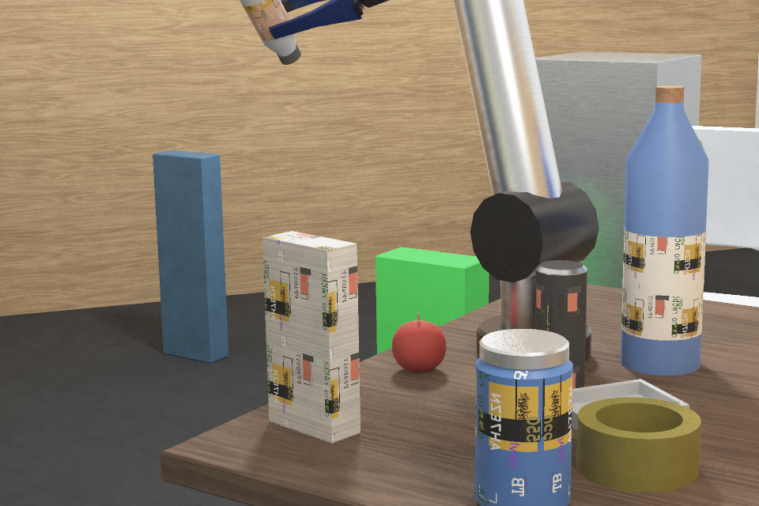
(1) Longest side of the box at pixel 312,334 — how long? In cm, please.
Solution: 19.4 cm.
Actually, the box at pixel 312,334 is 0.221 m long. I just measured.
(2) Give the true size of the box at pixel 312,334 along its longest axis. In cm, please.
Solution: 22.1 cm.
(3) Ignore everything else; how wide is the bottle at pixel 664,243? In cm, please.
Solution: 9.7 cm.
